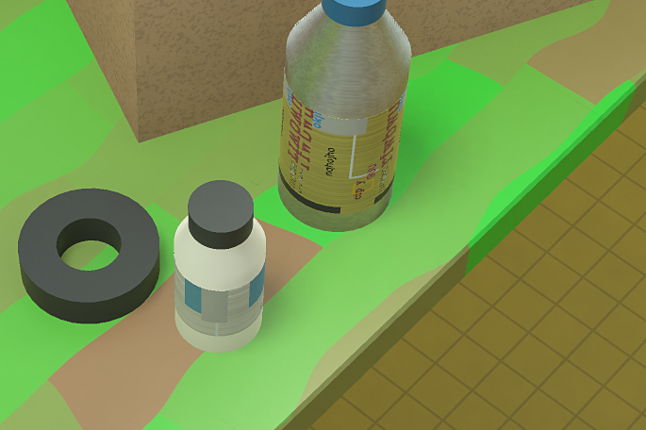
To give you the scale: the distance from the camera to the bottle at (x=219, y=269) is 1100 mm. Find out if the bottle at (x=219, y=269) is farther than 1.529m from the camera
No
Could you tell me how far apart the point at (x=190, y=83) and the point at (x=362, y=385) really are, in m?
I get 1.206m.
